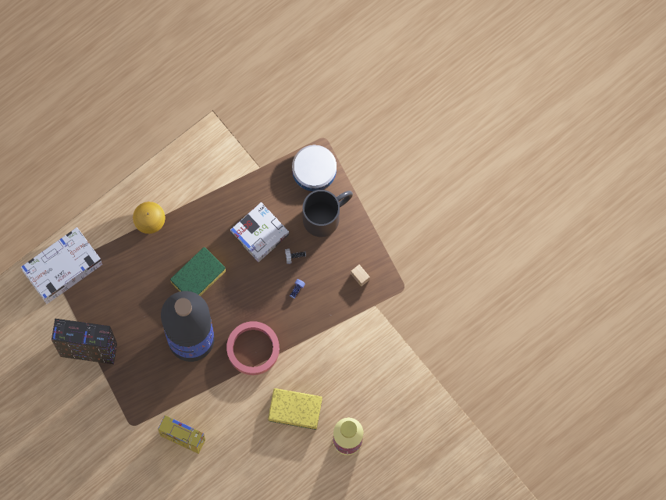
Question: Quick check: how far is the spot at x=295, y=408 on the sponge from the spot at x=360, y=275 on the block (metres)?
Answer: ~0.28 m

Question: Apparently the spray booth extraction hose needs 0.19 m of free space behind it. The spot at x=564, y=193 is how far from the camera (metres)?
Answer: ~5.46 m

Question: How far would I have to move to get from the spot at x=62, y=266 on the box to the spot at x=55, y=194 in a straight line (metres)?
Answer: ~0.74 m

